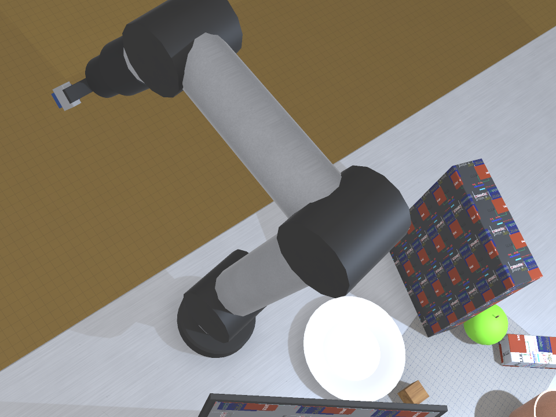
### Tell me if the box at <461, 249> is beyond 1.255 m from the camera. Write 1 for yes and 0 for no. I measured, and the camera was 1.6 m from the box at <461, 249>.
1

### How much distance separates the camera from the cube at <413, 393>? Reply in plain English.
The z-distance from the camera to the cube at <413, 393> is 1.693 m.

